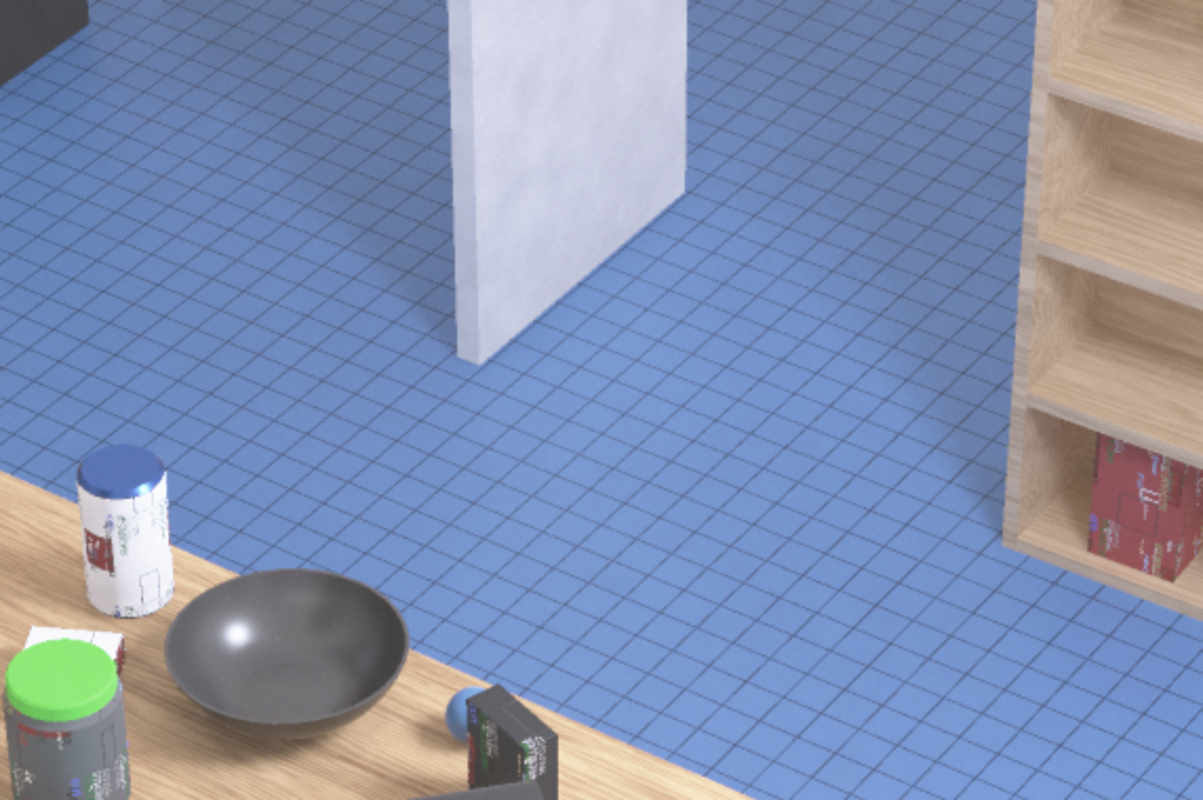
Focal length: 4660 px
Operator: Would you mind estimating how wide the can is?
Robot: 0.06 m
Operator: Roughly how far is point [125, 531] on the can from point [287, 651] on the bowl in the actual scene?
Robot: 0.15 m
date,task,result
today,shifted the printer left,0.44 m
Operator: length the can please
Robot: 0.13 m
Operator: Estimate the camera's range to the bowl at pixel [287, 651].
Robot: 3.49 m
